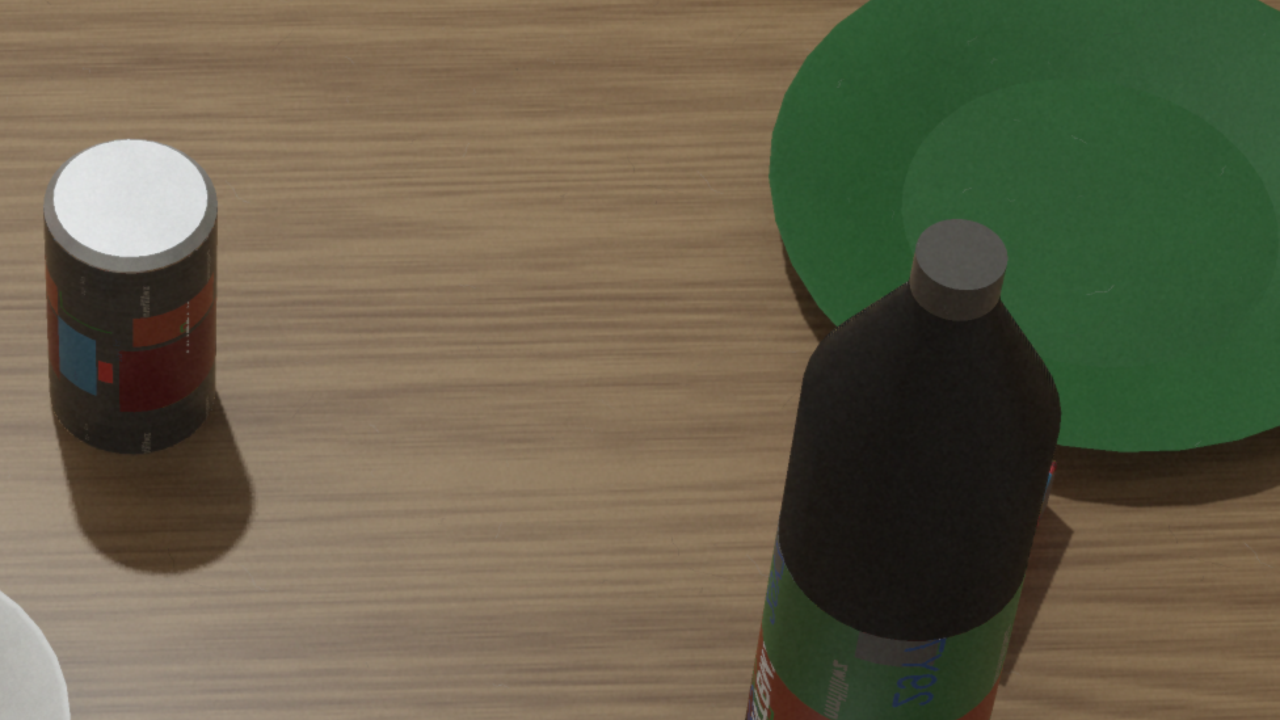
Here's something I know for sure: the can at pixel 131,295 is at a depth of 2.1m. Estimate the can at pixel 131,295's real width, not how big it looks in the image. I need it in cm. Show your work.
Depth = 210.0 cm, as given
Opposite edges: (46, 297), (215, 297)
Size in pixels = 215 - 46 = 169 px
Focal length ≈ 4680 px
Actual size = depth * size in pixels / focal length = 210.0 * 169 / 4680 = 7.6 cm
